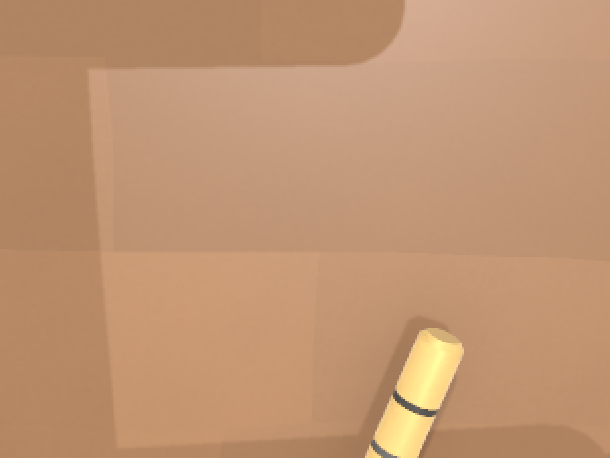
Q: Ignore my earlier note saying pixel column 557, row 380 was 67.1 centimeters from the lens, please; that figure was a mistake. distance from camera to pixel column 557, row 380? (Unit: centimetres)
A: 15.3
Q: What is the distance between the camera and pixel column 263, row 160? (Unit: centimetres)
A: 14.1
